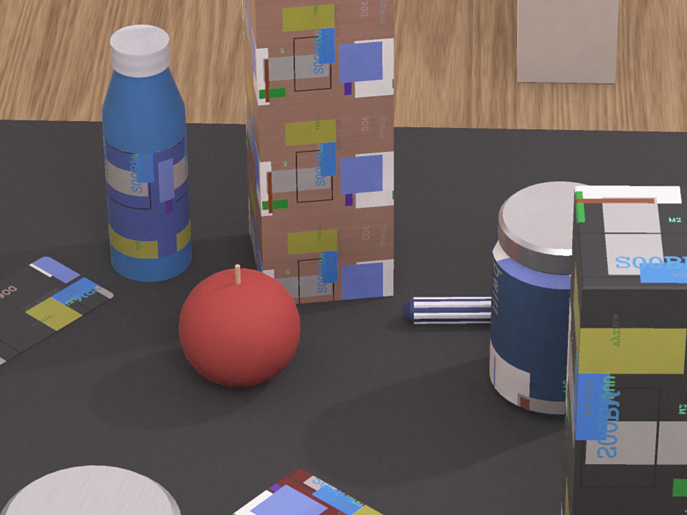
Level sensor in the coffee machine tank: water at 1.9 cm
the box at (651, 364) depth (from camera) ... 133 cm.
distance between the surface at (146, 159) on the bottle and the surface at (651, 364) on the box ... 37 cm.
